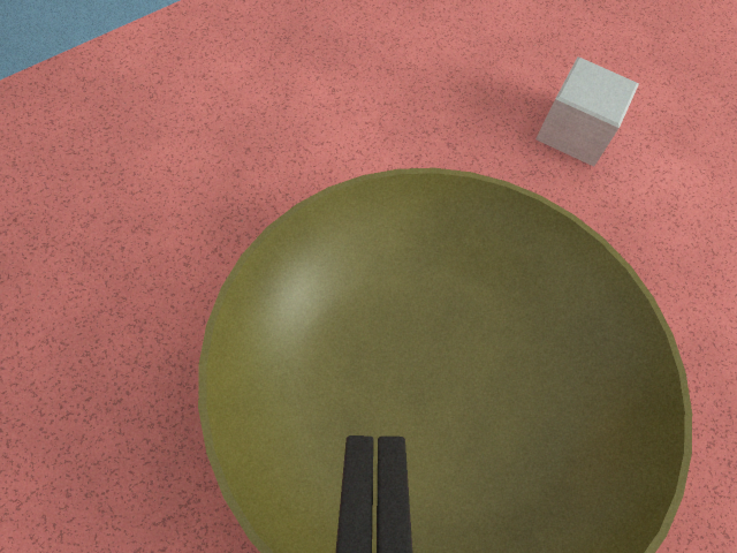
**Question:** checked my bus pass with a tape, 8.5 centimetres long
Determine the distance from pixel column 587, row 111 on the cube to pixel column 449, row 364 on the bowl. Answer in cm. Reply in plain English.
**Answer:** From pixel column 587, row 111 on the cube to pixel column 449, row 364 on the bowl it is 15 cm.

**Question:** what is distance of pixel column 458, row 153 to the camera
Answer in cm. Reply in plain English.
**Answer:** The distance between the lens and pixel column 458, row 153 is 37.4 cm.

